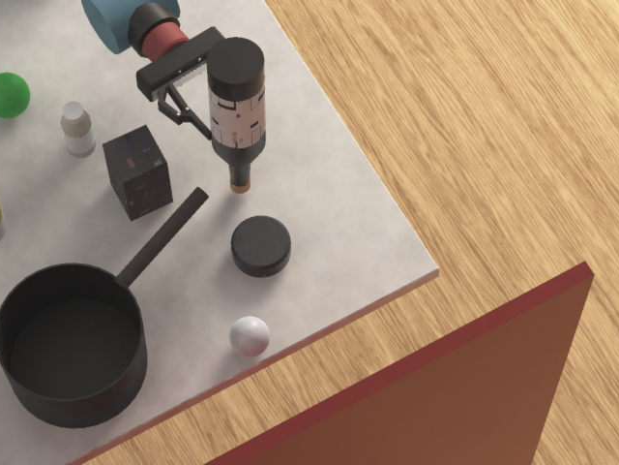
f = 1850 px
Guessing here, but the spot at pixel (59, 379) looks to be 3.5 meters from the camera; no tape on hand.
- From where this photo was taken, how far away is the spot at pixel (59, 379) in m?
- Approximately 2.56 m.
